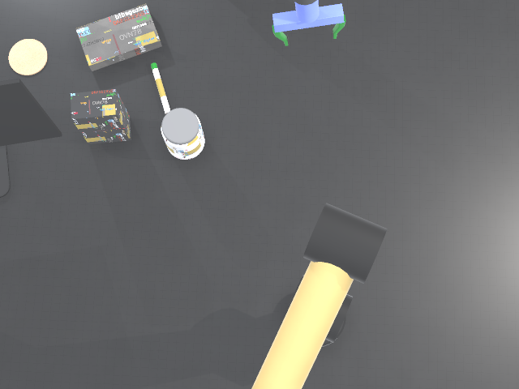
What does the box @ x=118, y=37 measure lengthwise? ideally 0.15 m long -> 0.17 m
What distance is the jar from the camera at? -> 1.89 m
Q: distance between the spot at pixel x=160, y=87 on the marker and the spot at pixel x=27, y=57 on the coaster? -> 0.32 m
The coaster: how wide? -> 0.09 m
